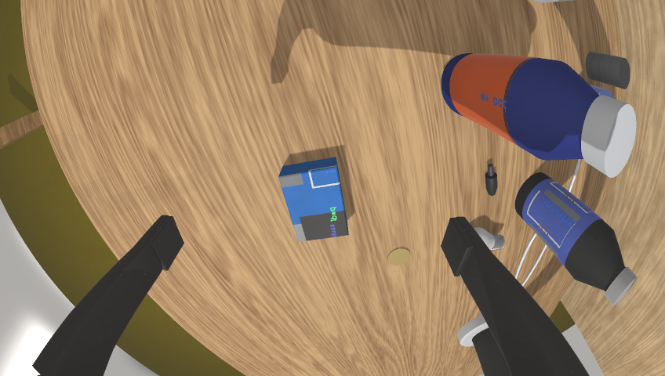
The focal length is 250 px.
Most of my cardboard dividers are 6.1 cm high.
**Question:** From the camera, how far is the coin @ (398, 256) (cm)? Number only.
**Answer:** 24.1

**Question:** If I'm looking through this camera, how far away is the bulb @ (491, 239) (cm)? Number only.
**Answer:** 21.1

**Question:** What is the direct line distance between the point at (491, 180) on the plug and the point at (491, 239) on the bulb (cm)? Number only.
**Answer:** 6.4

